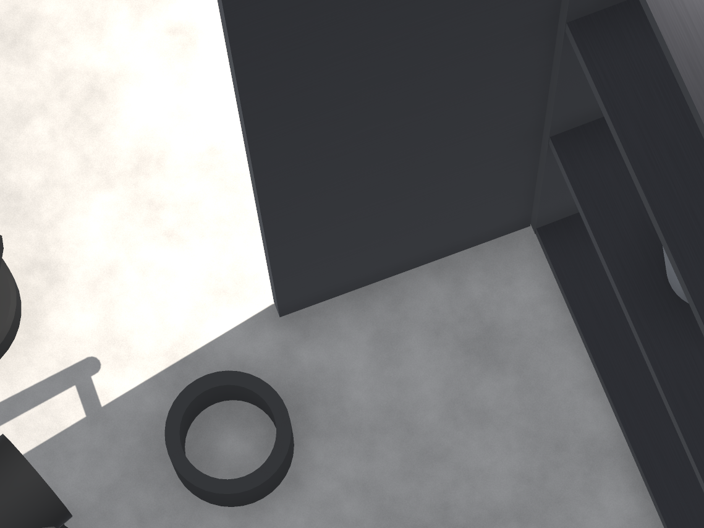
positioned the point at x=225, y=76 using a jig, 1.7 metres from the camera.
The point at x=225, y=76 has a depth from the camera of 1.7 metres.
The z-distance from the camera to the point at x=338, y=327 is 1.6 metres.
